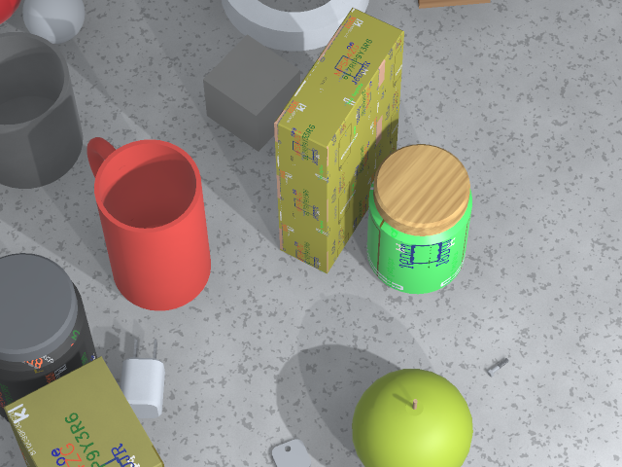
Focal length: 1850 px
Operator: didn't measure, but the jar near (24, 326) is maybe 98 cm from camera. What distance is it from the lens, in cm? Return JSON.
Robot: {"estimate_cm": 108}
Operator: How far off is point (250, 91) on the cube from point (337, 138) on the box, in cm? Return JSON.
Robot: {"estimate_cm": 16.2}
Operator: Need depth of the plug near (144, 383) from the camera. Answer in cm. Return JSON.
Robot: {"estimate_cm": 116.6}
